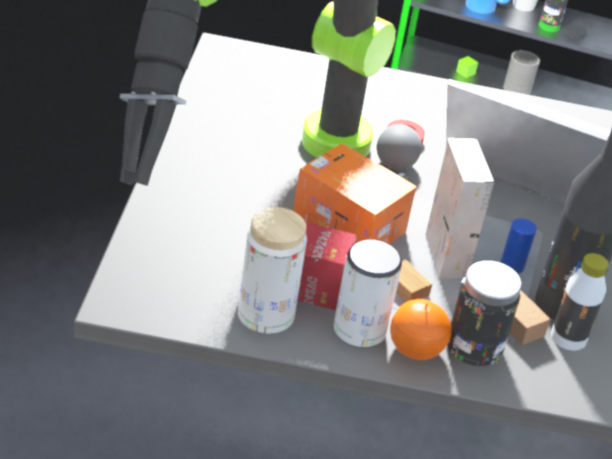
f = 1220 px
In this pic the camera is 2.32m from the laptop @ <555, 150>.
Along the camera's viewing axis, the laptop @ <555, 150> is 2.32m out.
